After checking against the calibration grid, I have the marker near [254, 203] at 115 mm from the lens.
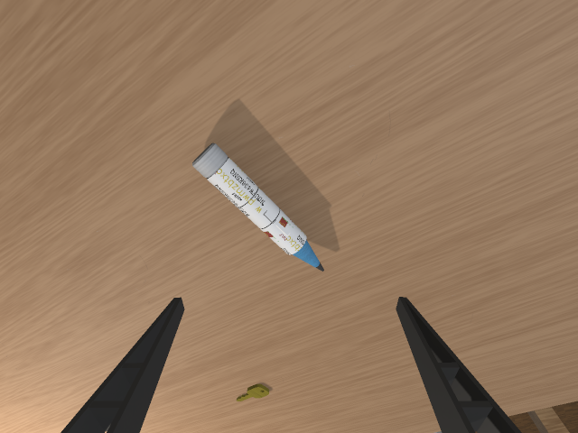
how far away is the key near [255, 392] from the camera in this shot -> Approx. 215 mm
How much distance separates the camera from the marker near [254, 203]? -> 115 mm
